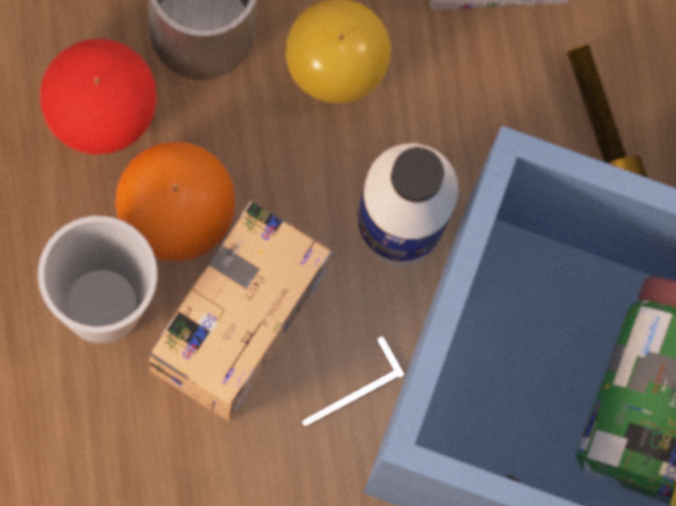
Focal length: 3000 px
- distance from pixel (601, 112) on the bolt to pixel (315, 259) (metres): 0.21
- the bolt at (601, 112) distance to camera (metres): 1.83
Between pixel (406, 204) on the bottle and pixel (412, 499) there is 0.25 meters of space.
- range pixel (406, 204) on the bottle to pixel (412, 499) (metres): 0.25
